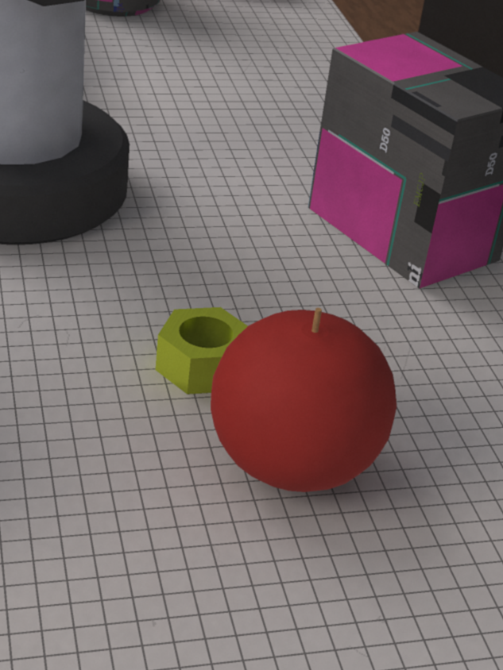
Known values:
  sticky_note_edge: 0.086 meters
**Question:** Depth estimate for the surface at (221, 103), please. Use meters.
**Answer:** 0.8

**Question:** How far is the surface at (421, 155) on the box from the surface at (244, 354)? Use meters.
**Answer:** 0.189

